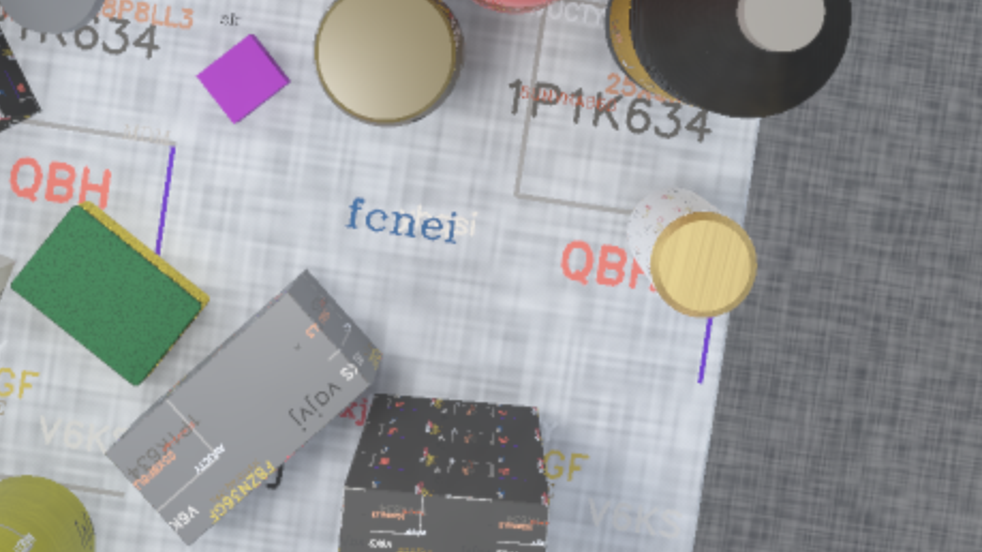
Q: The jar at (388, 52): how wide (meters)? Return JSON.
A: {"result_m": 0.075}
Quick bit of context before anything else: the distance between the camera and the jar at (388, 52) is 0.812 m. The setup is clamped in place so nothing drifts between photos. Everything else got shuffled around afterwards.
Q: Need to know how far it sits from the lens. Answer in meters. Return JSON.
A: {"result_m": 0.812}
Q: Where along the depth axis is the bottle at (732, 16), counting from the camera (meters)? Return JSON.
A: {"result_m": 0.623}
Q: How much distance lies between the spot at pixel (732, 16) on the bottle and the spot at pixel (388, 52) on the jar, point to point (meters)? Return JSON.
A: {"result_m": 0.245}
